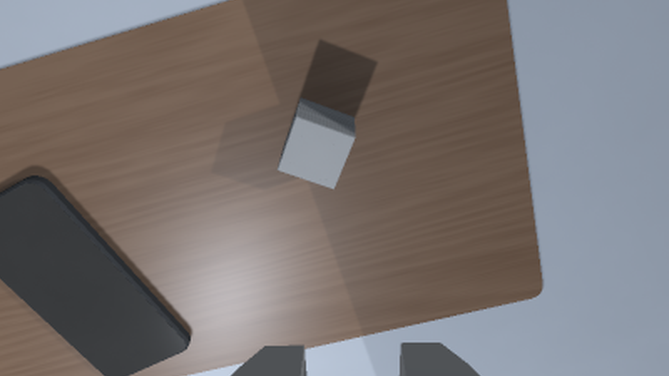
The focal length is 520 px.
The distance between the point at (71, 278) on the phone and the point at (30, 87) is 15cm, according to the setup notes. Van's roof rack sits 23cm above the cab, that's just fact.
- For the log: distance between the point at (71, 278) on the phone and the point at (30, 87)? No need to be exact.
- 15cm
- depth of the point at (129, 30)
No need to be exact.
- 34cm
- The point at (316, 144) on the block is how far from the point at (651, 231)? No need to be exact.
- 28cm
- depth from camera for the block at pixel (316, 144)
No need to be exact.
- 33cm
